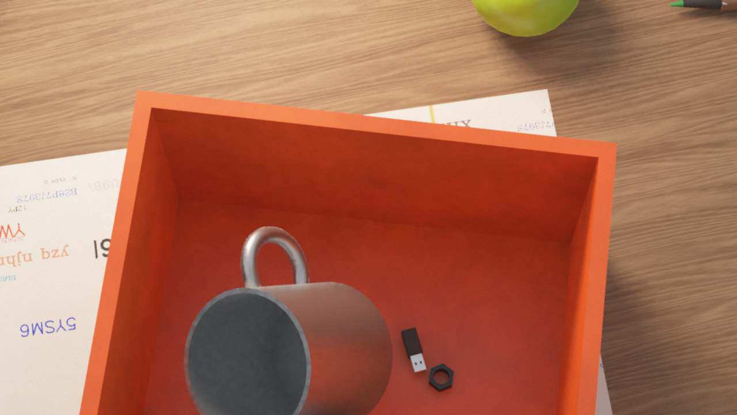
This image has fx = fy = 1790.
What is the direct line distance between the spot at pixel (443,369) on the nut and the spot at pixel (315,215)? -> 14.4 centimetres
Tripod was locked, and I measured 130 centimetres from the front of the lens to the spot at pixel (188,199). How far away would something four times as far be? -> 520 centimetres
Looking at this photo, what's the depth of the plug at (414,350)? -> 125.1 centimetres
